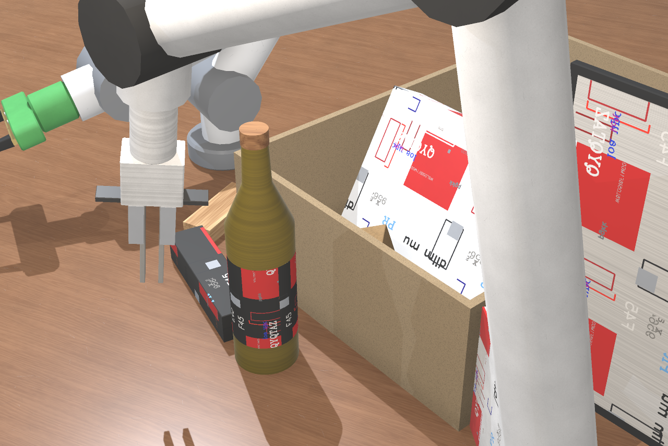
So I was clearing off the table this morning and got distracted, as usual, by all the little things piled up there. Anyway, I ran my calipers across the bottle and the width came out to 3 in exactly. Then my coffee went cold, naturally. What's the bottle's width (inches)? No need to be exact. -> 3 in
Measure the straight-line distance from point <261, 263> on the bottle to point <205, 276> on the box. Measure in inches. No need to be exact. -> about 8 in
